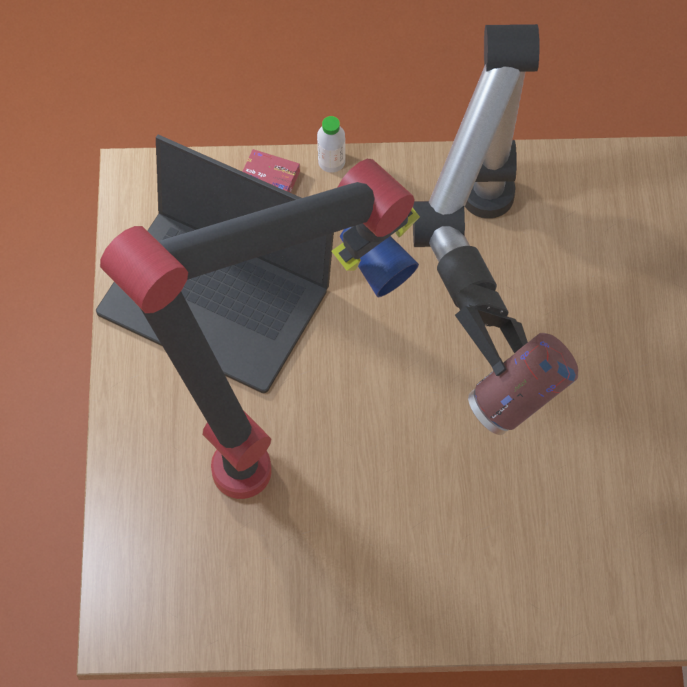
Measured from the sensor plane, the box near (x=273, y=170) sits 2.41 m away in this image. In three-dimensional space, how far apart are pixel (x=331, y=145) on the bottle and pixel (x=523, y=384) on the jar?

0.54 m

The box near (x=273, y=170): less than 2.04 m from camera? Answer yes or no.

no

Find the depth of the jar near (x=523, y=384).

1.98 m

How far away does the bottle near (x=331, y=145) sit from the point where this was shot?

2.38 m

